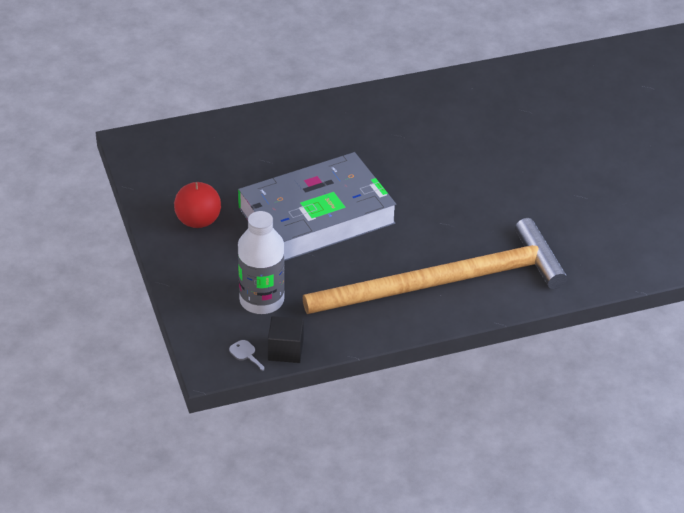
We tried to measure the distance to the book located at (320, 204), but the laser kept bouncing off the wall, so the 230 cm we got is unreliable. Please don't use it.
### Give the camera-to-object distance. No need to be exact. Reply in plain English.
Roughly 223 cm from the viewpoint.

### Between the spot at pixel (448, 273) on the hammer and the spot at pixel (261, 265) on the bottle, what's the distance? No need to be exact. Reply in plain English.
Just about 25 cm.

